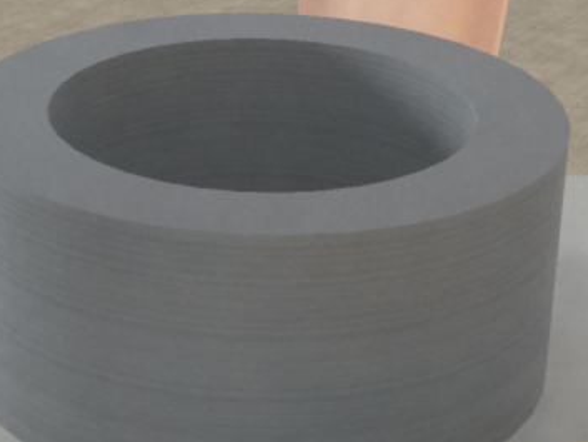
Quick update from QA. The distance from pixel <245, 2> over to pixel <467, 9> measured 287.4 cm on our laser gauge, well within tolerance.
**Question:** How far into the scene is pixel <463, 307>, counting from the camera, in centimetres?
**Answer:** 22.4 centimeters

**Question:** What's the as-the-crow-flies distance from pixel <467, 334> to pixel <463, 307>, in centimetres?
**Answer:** 0.4 centimeters

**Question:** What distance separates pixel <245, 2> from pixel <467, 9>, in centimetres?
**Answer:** 287.4 centimeters

